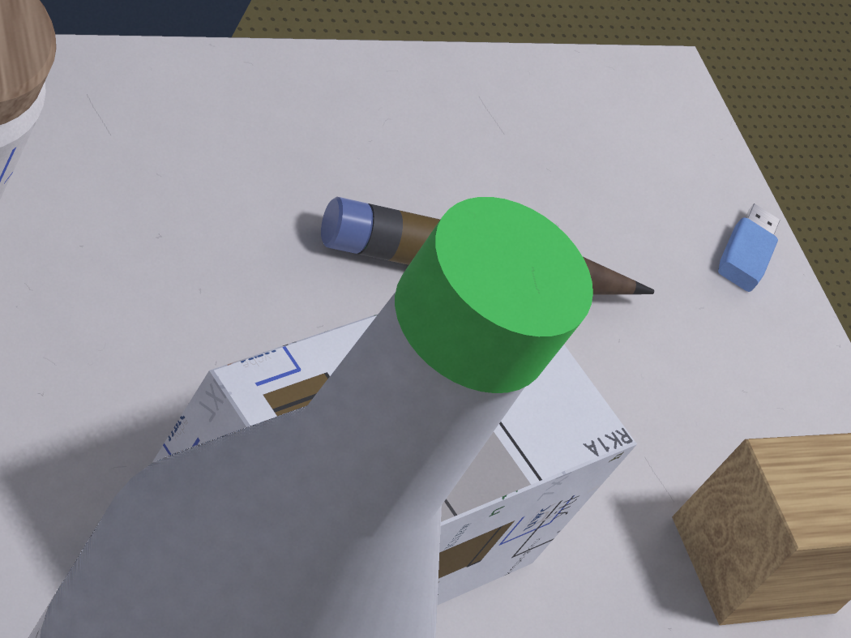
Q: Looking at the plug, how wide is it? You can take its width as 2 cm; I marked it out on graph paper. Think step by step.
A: Real size = 2.0 cm (as stated)
No estimate is needed, so the answer is 2.0 cm.
